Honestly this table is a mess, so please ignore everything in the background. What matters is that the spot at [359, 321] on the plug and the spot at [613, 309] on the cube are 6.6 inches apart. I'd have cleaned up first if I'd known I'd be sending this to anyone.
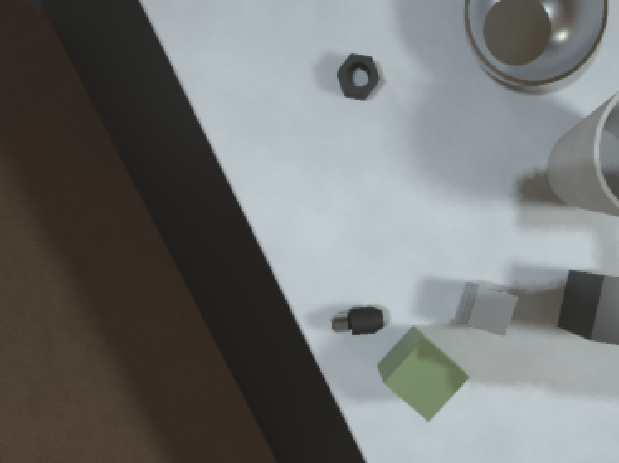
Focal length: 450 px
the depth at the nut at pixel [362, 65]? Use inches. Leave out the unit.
12.8
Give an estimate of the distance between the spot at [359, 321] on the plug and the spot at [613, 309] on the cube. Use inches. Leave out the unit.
6.6
